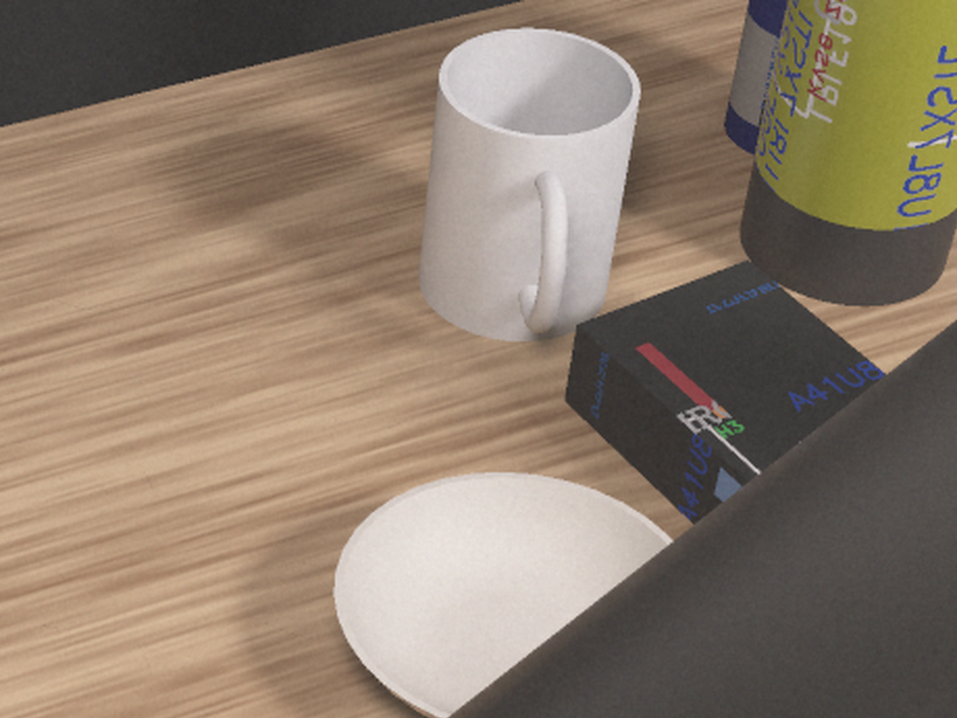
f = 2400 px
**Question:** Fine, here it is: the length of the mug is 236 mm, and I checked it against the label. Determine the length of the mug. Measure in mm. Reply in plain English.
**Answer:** Using the given value, 236 mm.

